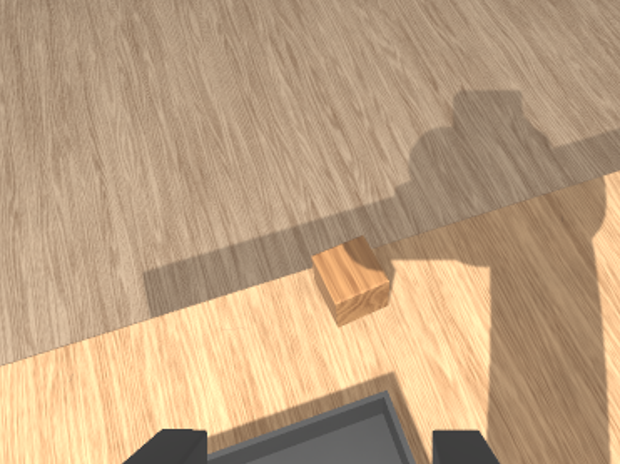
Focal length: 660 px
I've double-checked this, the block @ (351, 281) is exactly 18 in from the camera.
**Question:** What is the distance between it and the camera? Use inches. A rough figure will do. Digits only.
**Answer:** 18

